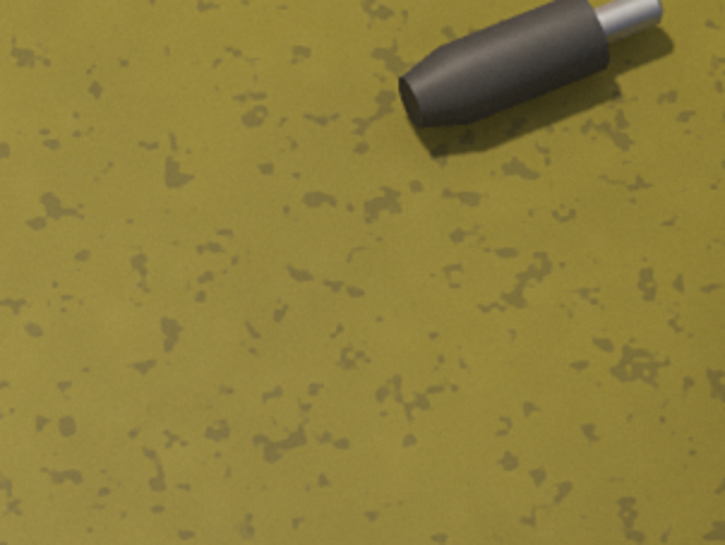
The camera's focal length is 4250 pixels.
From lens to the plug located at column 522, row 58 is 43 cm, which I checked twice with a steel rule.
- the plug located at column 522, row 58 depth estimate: 43 cm
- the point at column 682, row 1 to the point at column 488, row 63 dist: 3 cm
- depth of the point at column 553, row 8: 43 cm
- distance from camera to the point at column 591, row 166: 43 cm
